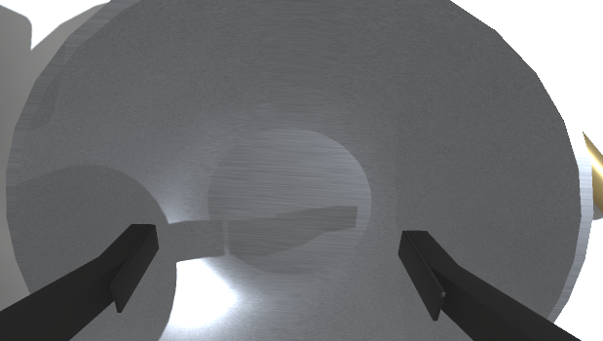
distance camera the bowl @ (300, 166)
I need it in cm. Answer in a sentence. The scene depth at the bowl @ (300, 166) is 14.2 cm.
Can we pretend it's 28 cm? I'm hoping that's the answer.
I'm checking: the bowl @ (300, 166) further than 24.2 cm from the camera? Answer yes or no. no
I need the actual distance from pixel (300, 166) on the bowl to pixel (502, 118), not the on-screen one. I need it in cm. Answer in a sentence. The distance from pixel (300, 166) on the bowl to pixel (502, 118) is 7.2 cm.
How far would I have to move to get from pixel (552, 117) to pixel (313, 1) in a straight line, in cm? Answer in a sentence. The 3D distance between pixel (552, 117) and pixel (313, 1) comes to 6.7 cm.
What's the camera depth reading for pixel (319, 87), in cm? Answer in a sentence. The scene depth at pixel (319, 87) is 12.4 cm.
